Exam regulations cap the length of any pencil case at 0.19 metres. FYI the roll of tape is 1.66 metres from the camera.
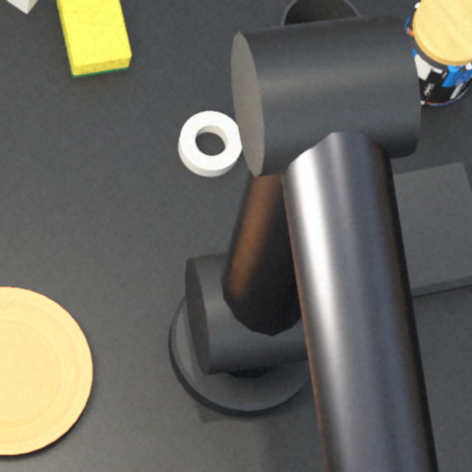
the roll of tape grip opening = 0.05 metres
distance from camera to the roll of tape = 1.66 metres
